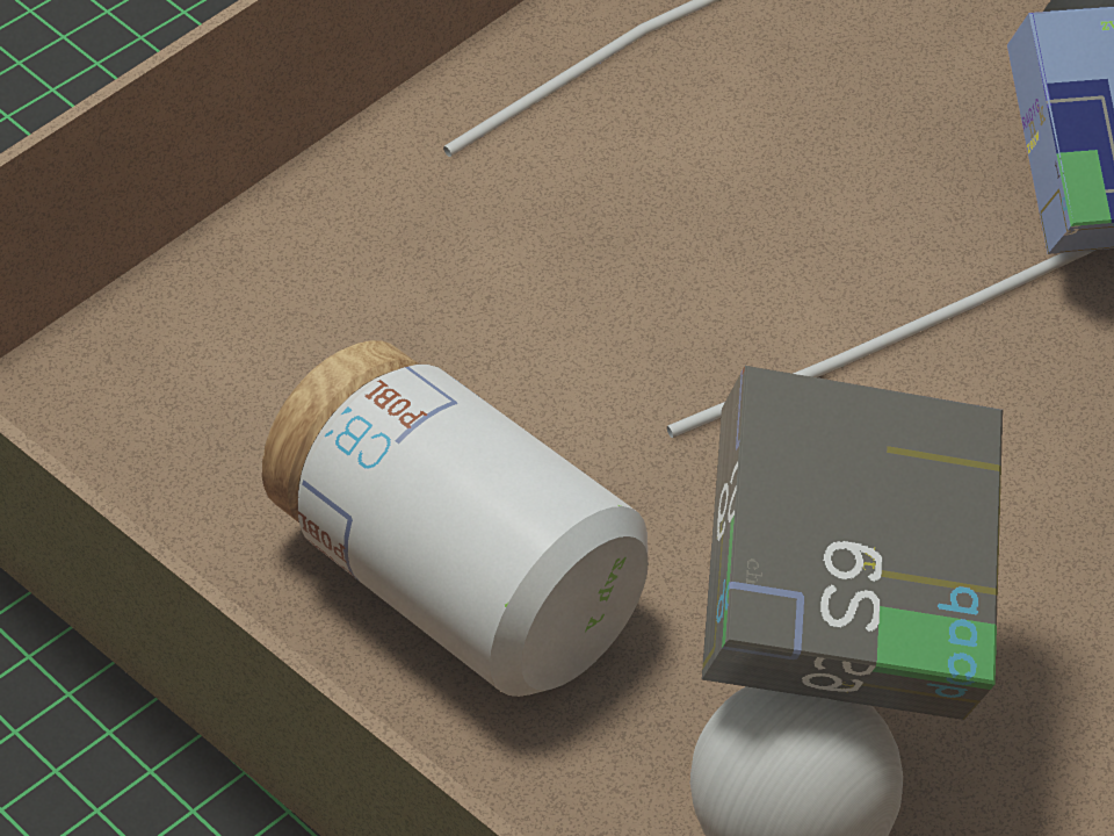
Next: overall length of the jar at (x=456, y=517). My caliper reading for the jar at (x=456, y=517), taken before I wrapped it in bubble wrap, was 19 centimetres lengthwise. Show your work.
Physical size ≈ 19.0 cm (as stated)
No estimate is needed, so the answer is 19.0 cm.
